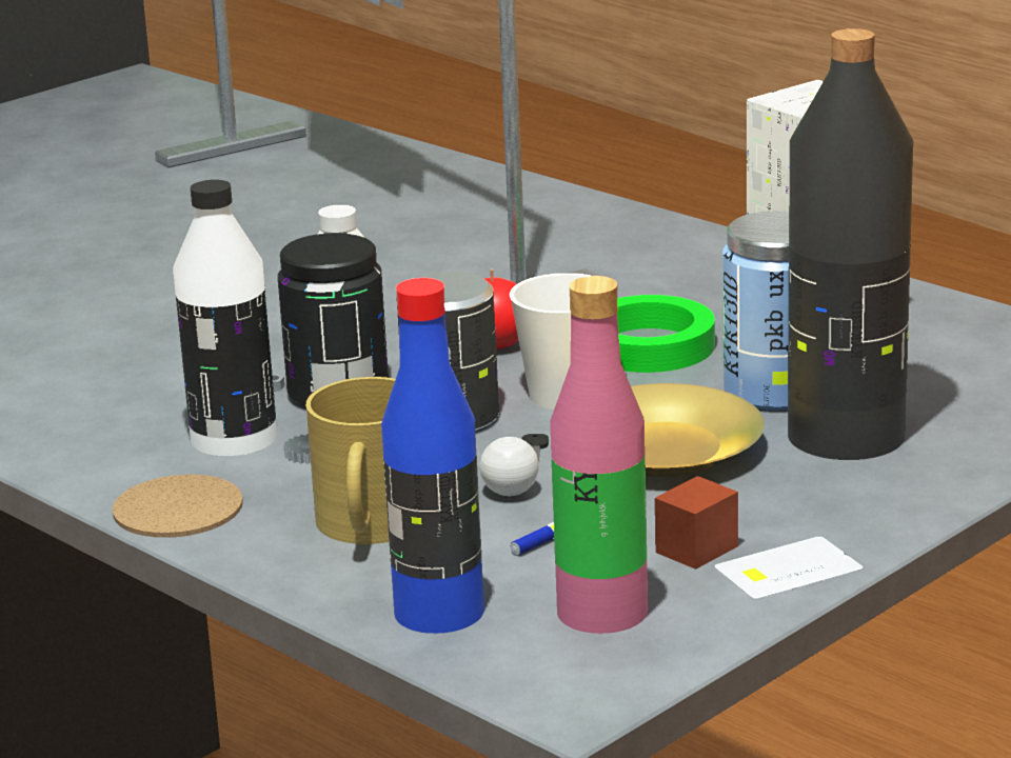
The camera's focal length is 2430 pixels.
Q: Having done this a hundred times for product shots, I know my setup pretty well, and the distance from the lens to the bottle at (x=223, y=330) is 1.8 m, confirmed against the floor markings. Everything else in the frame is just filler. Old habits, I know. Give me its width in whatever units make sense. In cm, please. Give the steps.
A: Distance = 180.0 cm (given)
Opposite edges: (178, 322), (267, 313)
Size in pixels = √((267 − 178)² + (322 − 313)²) = 89 px
Physical size = distance × size in pixels ÷ focal length = 180.0 × 89 ÷ 2430 = 6.6 cm
